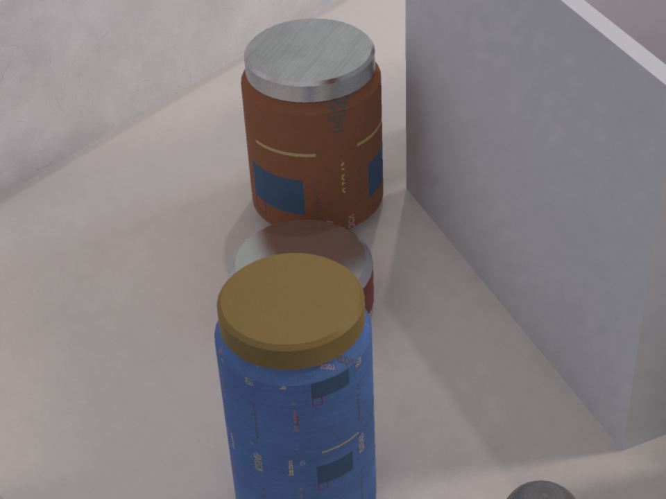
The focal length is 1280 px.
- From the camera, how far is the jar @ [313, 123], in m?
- 0.76 metres
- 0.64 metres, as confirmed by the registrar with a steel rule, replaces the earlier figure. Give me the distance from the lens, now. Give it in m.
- 0.64 metres
